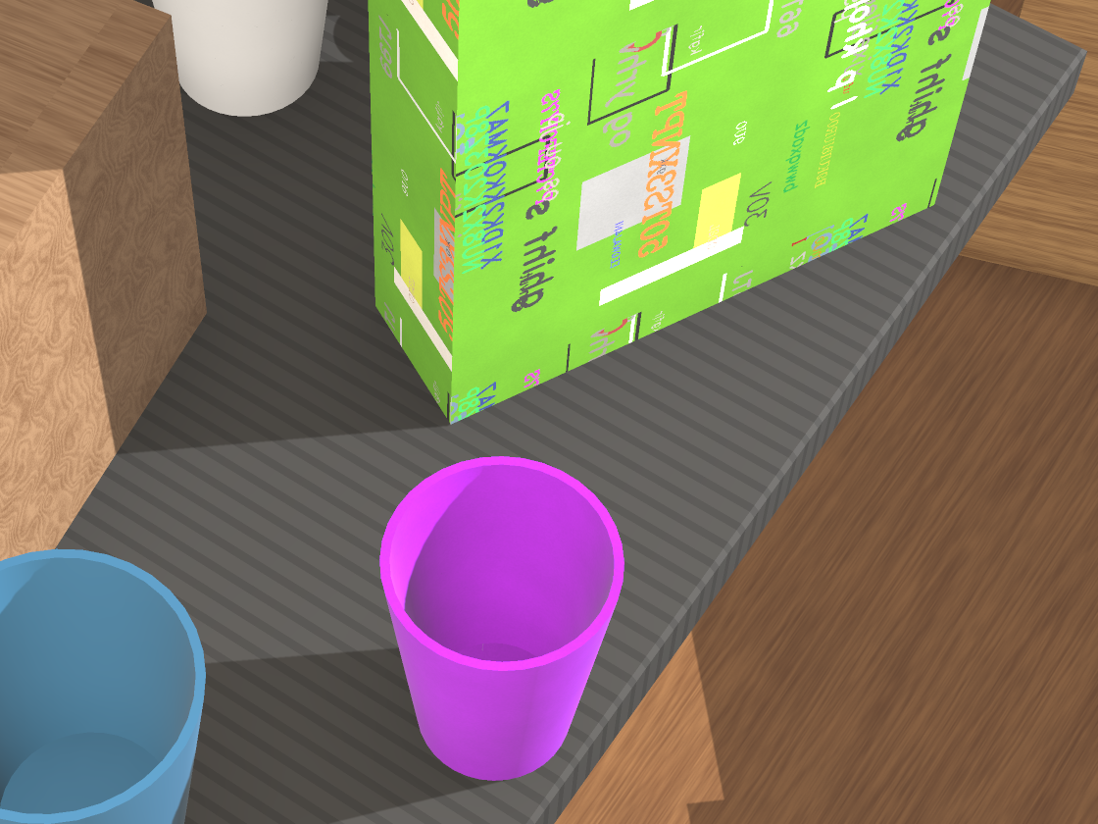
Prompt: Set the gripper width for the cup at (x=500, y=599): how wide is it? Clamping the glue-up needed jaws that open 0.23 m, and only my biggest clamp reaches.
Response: 0.069 m

